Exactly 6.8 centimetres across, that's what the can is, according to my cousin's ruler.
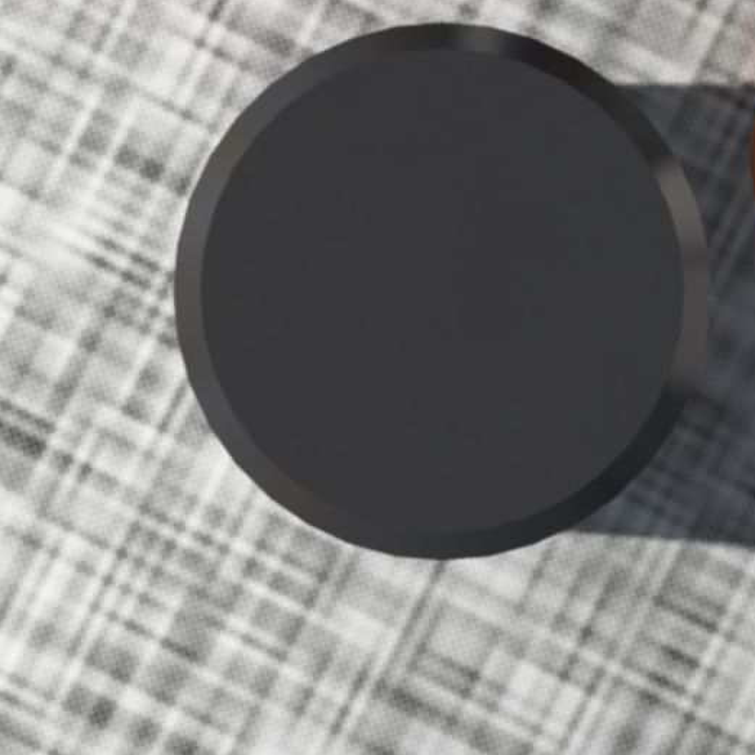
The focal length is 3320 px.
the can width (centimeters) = 6.8
